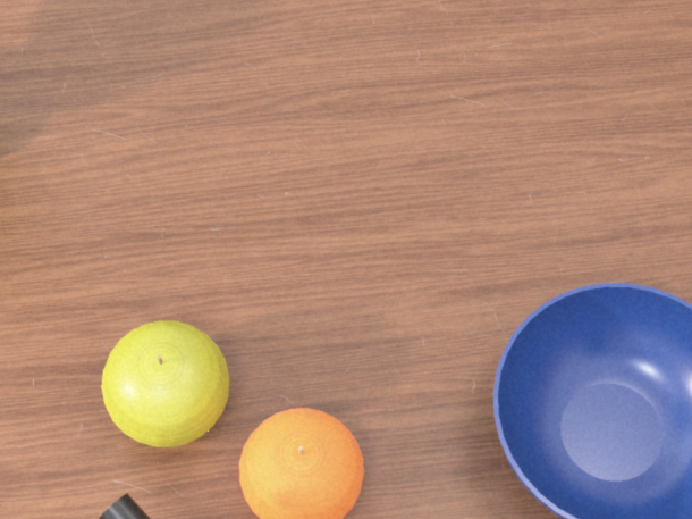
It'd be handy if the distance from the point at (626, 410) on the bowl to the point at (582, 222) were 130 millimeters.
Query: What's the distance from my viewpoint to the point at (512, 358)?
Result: About 958 millimeters
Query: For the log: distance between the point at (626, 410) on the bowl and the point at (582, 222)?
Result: About 144 millimeters
